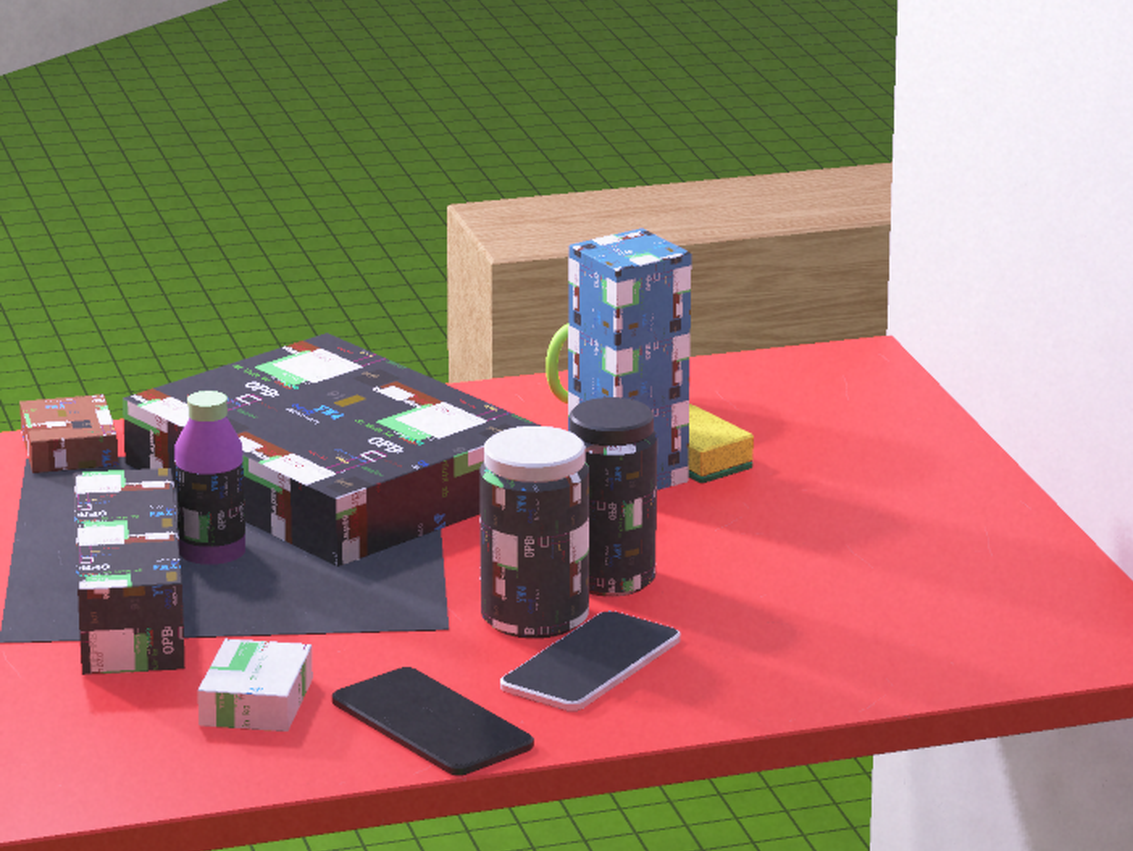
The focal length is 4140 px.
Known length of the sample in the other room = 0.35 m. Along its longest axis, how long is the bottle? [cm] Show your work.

Depth ≈ 318.0 cm
Endpoints: (206, 391), (212, 564)
Apparent span = √((212 − 206)² + (564 − 391)²) = 173 px
True span = depth × apparent span ÷ focal length = 318.0 × 173 ÷ 4140 = 13.3 cm
